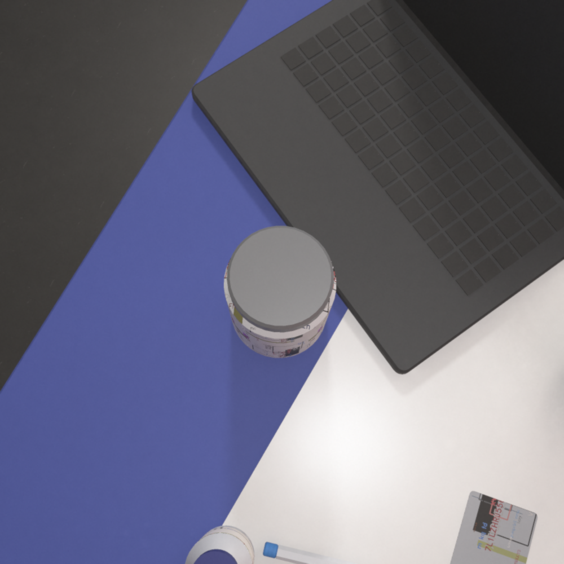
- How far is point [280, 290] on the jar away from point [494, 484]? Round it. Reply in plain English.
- A string stretched from point [280, 290] on the jar to point [494, 484] would measure 0.24 meters.
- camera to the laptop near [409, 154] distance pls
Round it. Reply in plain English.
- In camera coordinates, the laptop near [409, 154] has a depth of 0.62 meters.
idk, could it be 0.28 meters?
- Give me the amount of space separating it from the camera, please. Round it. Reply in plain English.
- Relative to the camera, the laptop near [409, 154] sits at a depth of 0.62 meters.
